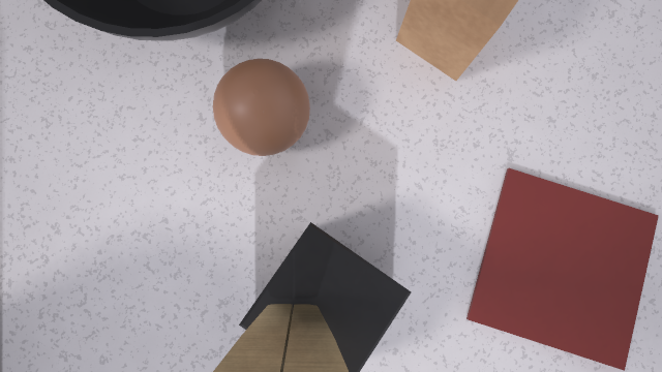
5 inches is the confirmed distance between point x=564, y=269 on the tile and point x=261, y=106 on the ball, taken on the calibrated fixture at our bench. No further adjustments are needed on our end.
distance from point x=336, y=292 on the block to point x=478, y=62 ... 4 inches
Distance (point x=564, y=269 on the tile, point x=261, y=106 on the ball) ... 5 inches
